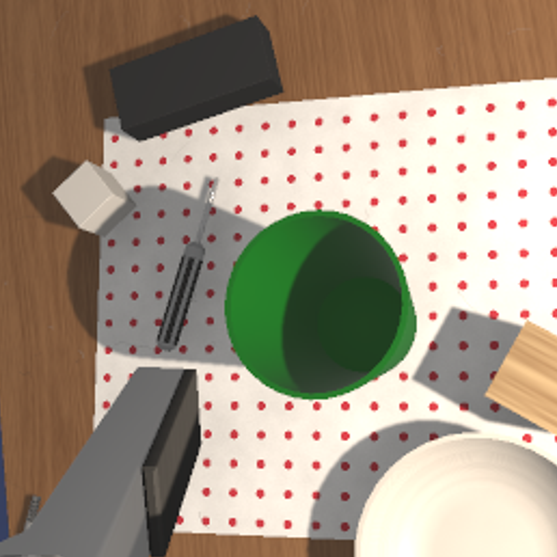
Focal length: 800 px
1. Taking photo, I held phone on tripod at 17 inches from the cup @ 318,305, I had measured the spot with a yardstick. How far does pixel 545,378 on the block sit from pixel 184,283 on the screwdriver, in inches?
8
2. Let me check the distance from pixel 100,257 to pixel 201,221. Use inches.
3
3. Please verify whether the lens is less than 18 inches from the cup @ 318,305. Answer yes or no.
yes
